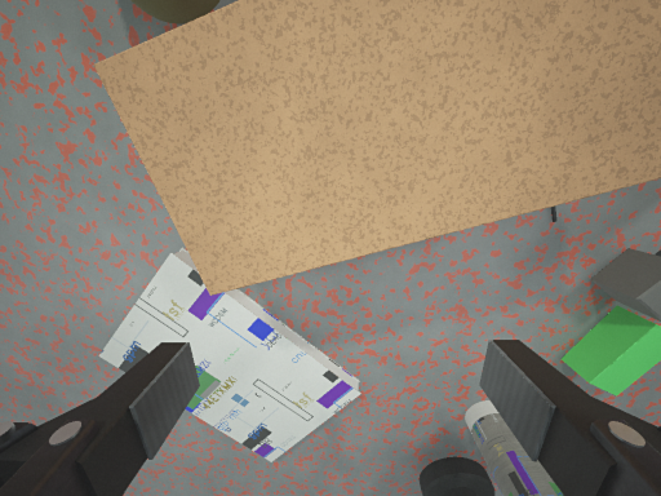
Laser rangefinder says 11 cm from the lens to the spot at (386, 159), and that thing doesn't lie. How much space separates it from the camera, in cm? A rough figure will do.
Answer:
11 cm
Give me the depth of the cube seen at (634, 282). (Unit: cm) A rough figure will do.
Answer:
roughly 18 cm
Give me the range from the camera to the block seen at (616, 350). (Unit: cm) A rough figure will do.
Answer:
roughly 21 cm
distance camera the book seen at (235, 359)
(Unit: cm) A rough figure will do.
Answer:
roughly 24 cm
